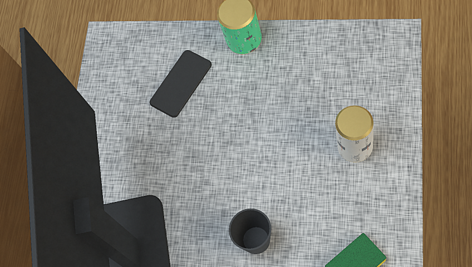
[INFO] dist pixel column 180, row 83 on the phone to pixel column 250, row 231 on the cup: 0.34m
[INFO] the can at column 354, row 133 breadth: 0.06m
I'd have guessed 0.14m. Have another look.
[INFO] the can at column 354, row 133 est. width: 0.06m
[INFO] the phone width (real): 0.07m
